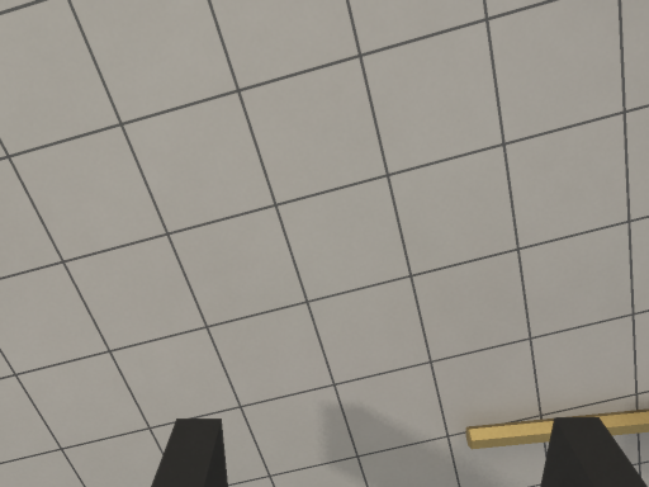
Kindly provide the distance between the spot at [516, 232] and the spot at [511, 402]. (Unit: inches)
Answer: 1.6
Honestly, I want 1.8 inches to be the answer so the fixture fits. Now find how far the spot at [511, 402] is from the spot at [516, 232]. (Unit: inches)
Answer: 1.6
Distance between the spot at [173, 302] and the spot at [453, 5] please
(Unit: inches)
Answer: 2.9
